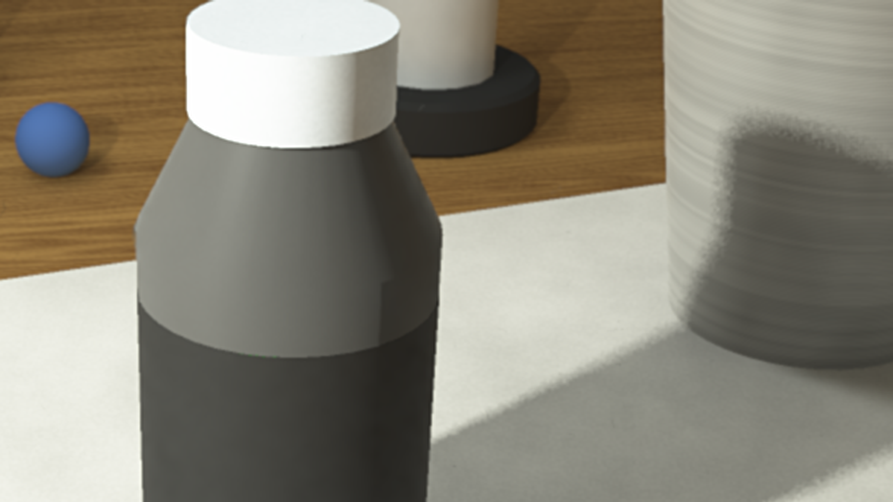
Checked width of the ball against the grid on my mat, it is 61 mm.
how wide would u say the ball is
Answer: 61 mm
